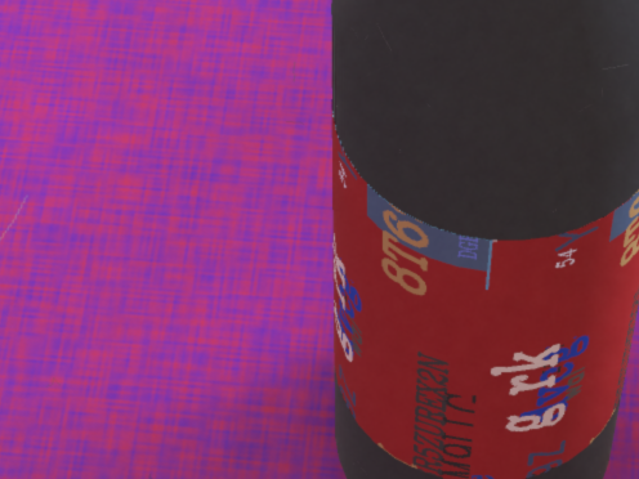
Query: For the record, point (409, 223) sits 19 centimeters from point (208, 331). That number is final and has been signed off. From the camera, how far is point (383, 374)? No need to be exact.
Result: 65 centimeters.
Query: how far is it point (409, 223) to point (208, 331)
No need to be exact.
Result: 19 centimeters.
